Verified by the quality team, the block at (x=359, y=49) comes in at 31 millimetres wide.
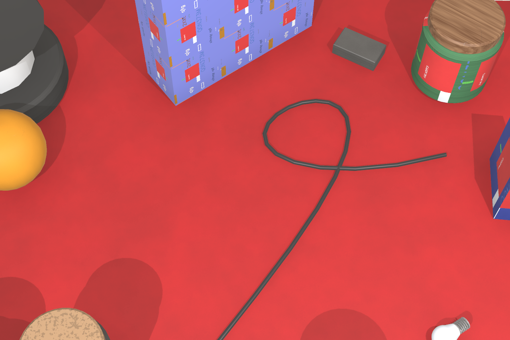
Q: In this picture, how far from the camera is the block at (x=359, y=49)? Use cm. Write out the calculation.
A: Actual span: about 3.1 cm (given)
Endpoints: (353, 61), (364, 35)
Span in pixels = sqrt((364 - 353)^2 + (61 - 35)^2) = 28 px
Focal length: about 820 px
Depth = focal length * actual span / span in pixels = 820 * 3.1 / 28 = 90.8 cm
